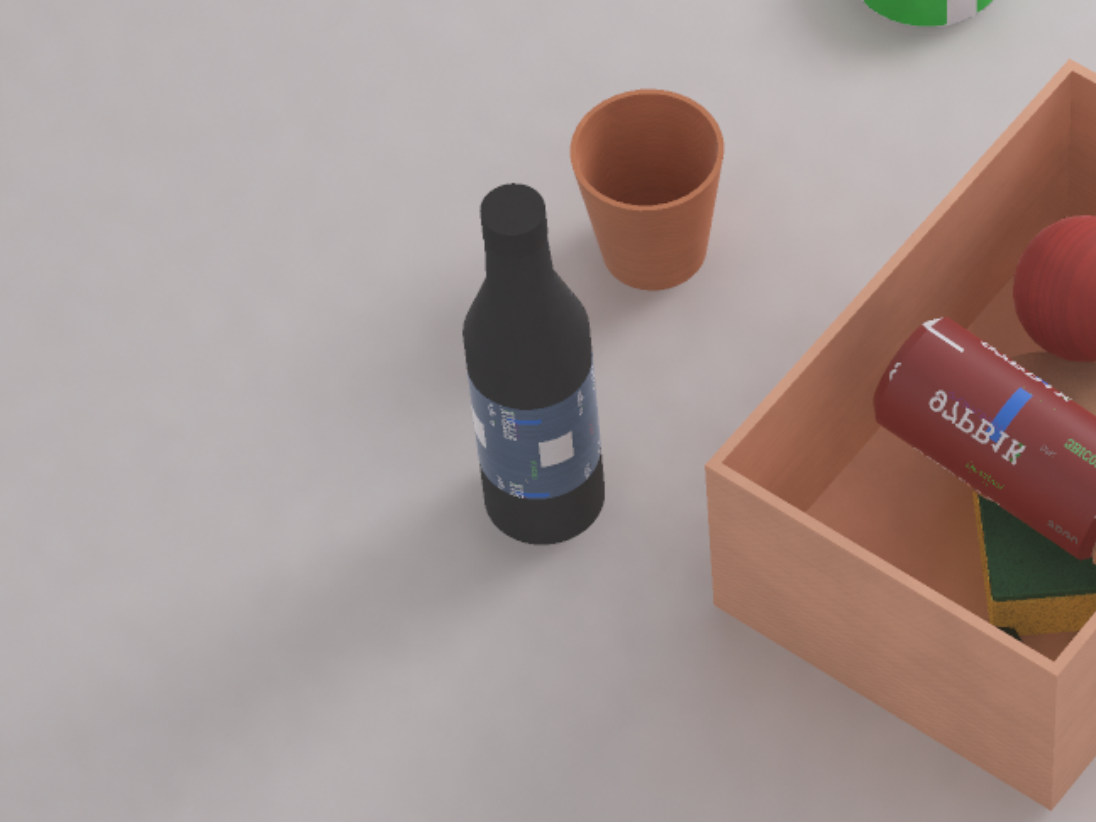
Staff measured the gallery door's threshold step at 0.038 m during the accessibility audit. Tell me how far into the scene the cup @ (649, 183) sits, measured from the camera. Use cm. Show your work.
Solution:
Real size: about 6.7 cm
Edge pixels: (580, 189), (715, 189)
Apparent size = 715 - 580 = 135 px
Focal length: about 4940 px
Depth = focal length * real size / apparent size = 4940 * 6.7 / 135 = 245.2 cm
